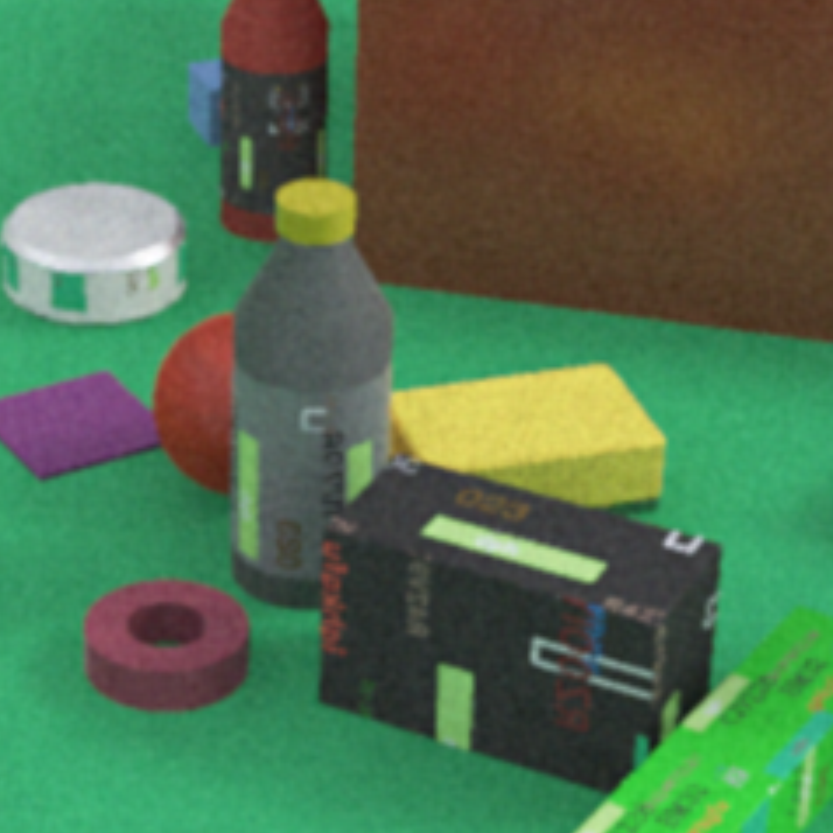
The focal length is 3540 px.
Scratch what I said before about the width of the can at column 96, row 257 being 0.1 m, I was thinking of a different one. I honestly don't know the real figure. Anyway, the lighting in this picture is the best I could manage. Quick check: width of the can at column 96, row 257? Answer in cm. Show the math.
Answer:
Depth ≈ 161.7 cm
Opposite edges: (5, 257), (183, 257)
Size in pixels = 183 − 5 = 178 px
Real size = depth × size in pixels / focal length = 161.7 × 178 / 3540 = 8.1 cm
